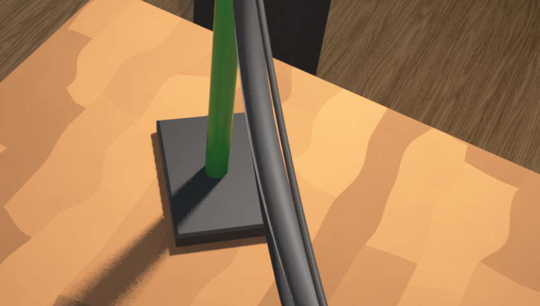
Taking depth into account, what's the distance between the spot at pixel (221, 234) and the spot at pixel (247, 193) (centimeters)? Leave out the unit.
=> 3.7
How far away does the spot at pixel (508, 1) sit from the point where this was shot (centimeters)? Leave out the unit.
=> 222.6
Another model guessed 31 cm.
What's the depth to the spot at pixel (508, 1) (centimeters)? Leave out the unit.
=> 222.6
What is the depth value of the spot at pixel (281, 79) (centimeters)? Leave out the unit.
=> 65.9
